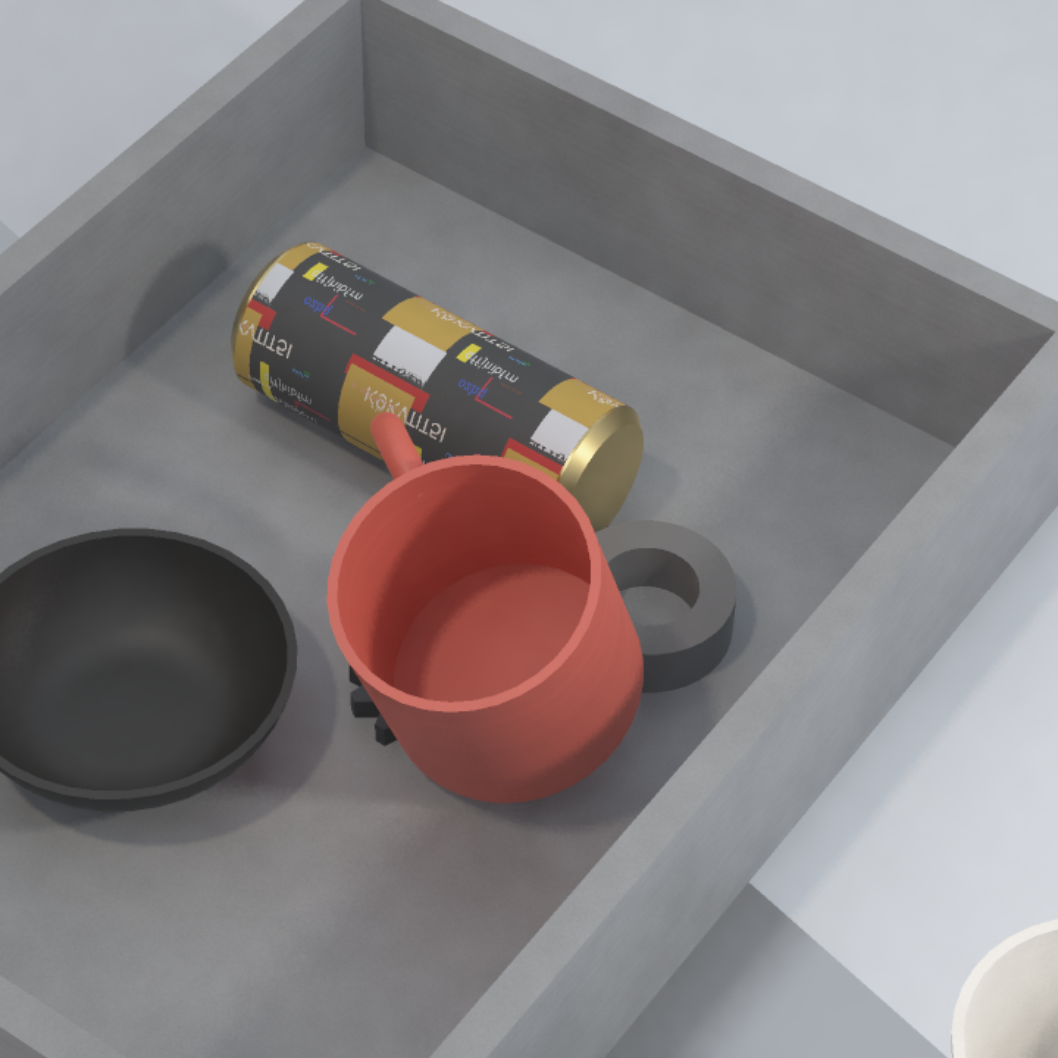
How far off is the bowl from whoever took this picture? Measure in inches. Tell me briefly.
I'd say 40.9 inches.
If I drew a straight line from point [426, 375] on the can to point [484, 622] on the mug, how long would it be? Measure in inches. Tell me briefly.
Estimated: 3.4 inches.
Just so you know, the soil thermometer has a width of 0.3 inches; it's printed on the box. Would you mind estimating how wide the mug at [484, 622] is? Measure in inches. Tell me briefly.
3.9 inches
